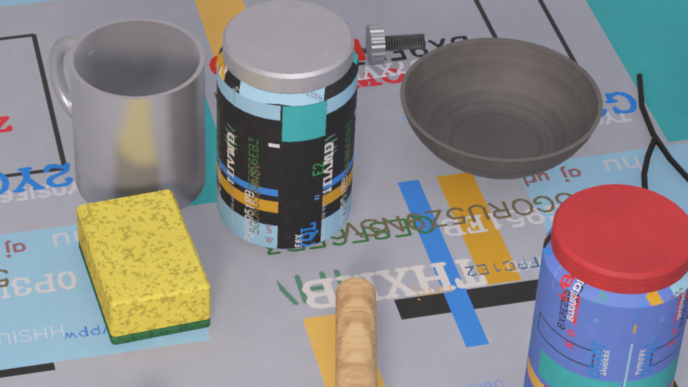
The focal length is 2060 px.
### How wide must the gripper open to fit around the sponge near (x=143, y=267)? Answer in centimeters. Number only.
6.9

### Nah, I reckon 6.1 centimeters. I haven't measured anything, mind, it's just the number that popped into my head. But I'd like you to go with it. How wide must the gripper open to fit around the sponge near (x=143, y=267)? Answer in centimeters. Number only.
6.9

